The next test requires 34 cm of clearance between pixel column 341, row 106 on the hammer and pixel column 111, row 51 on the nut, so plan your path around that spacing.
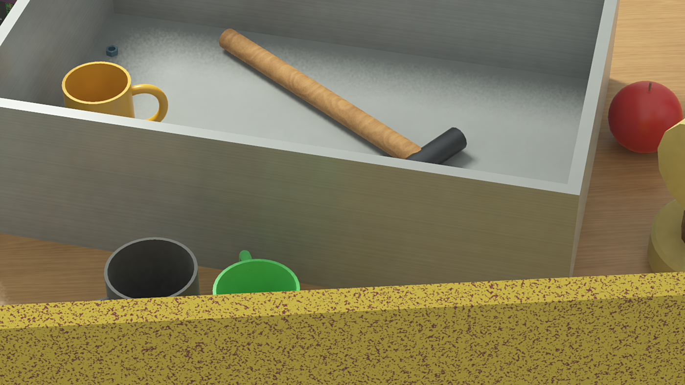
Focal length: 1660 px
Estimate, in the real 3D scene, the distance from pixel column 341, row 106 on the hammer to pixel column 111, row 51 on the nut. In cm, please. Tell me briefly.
Close to 29 cm.

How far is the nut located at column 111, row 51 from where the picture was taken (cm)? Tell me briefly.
That's 191 cm.

